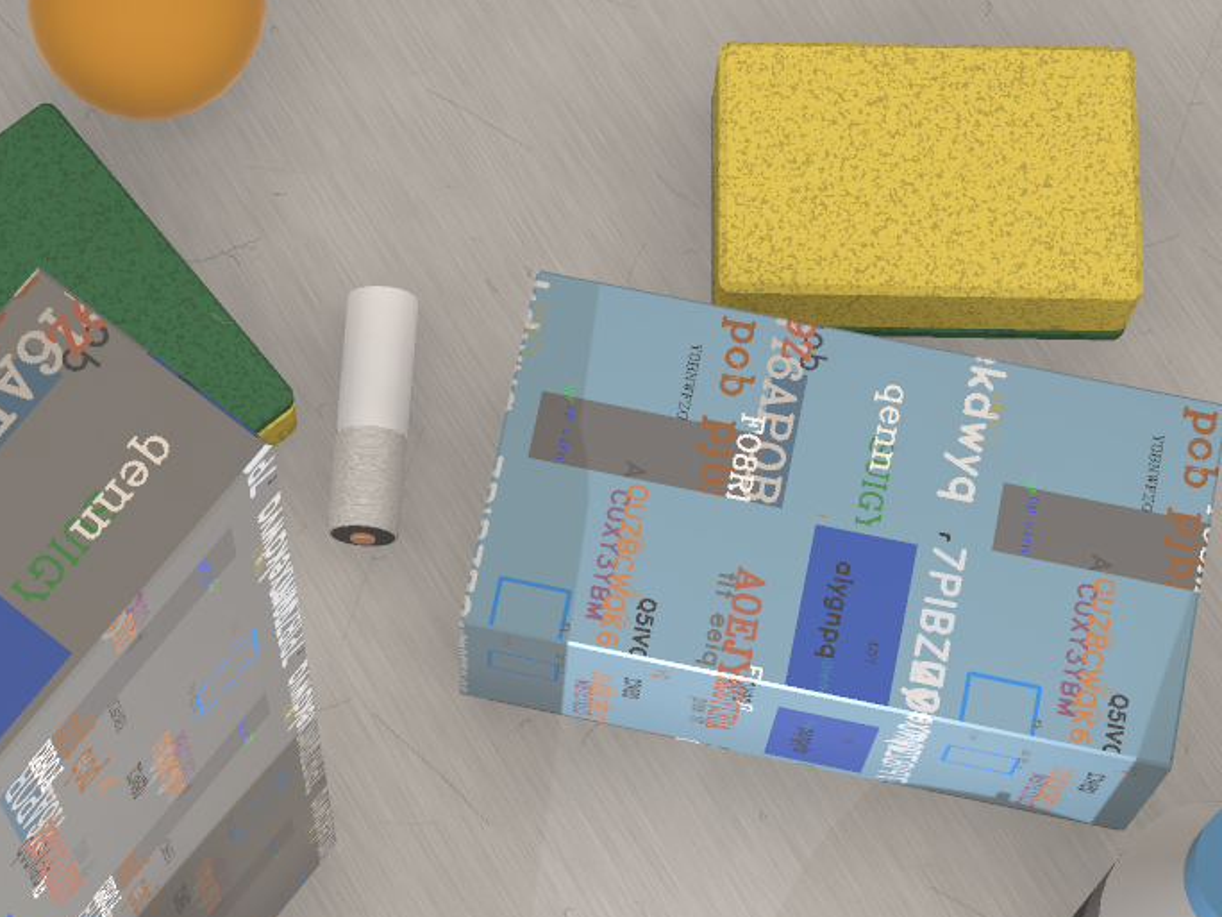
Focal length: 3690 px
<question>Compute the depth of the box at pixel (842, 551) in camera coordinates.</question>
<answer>About 87.2 cm from the camera.</answer>
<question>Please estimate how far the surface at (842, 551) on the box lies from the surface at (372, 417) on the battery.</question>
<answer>Roughly 13.3 cm in a straight line.</answer>
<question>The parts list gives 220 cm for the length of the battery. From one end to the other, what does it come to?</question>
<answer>It looks closer to 6.7 cm, so I'd double-check that 220 cm.</answer>
